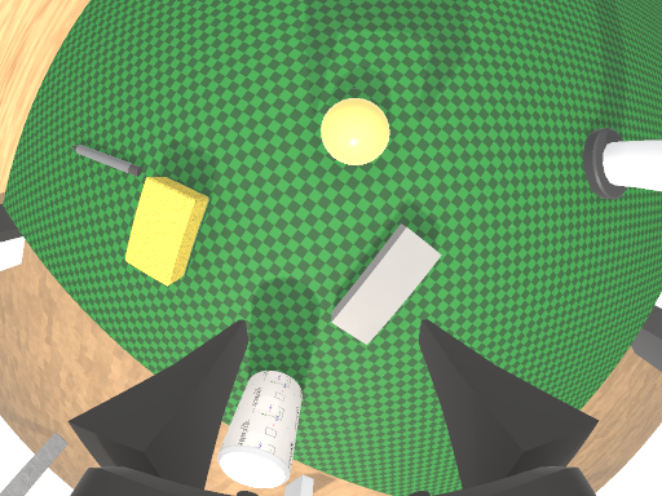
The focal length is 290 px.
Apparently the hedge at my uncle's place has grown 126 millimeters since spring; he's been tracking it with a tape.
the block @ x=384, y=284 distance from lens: 260 millimeters.
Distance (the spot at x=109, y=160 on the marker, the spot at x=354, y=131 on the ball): 268 millimeters.
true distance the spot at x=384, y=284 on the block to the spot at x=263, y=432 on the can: 170 millimeters.
